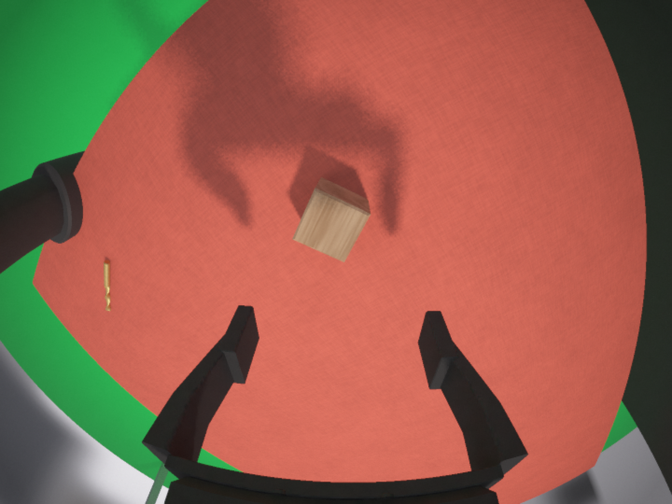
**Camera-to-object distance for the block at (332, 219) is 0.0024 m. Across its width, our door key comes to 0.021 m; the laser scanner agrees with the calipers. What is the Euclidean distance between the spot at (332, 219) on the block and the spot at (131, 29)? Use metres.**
Somewhere around 1.089 m.

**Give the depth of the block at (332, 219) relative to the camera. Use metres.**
It looks closer to 0.168 m, so I'd double-check that 0.0024 m.

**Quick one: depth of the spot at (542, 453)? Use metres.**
The spot at (542, 453) sits about 0.391 m away.

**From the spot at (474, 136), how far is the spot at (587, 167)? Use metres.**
Somewhere around 0.115 m.

